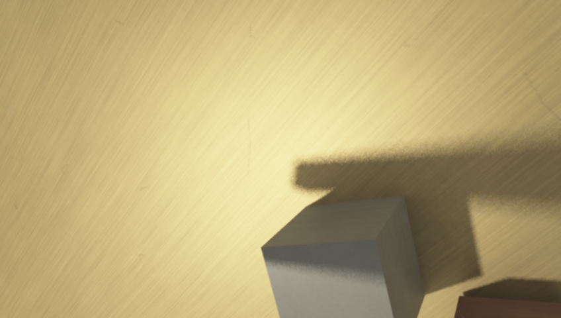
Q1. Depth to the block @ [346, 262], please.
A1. 10.9 cm

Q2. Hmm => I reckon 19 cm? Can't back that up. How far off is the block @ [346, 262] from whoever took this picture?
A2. 10.9 cm

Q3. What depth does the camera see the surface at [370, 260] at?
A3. 10.7 cm

